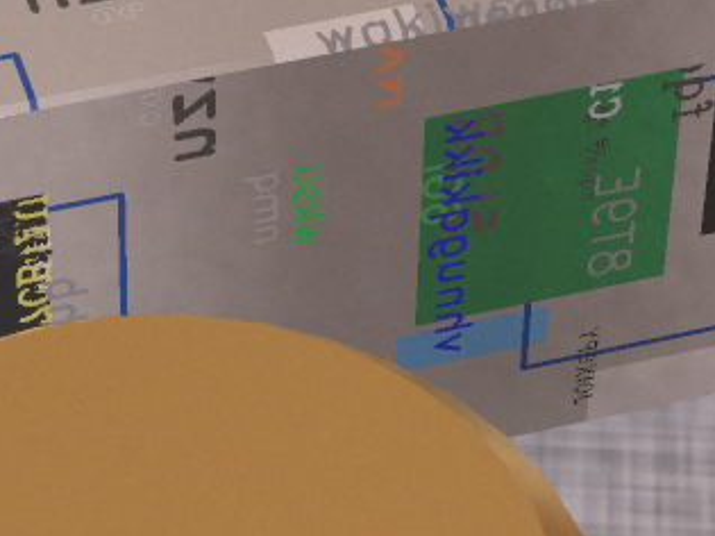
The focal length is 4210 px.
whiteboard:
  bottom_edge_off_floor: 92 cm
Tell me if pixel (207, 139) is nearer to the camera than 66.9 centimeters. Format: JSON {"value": true}
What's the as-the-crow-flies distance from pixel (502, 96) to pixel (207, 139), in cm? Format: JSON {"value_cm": 3.2}
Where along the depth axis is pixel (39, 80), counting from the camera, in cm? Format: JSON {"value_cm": 42.9}
